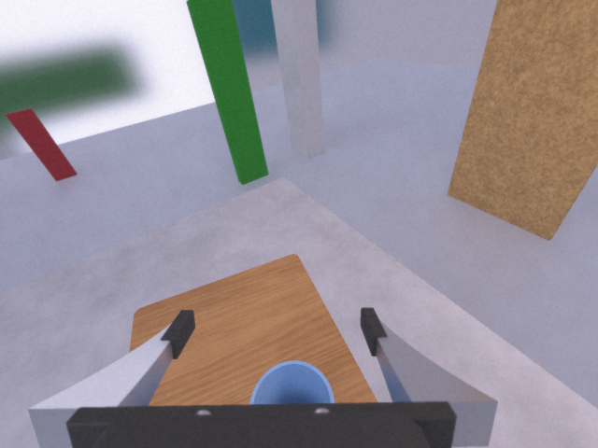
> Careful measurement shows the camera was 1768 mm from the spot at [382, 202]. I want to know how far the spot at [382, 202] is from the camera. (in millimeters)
1768 mm
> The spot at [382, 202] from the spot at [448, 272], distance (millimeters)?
625 mm
